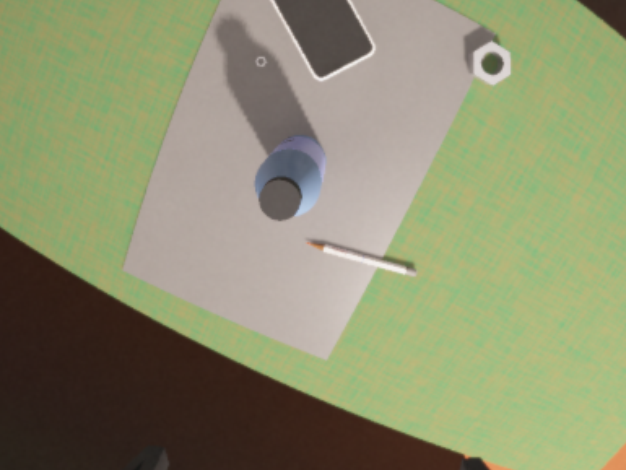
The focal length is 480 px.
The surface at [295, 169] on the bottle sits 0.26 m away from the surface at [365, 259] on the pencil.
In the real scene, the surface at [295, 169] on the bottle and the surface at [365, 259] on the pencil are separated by 0.26 m, point to point.
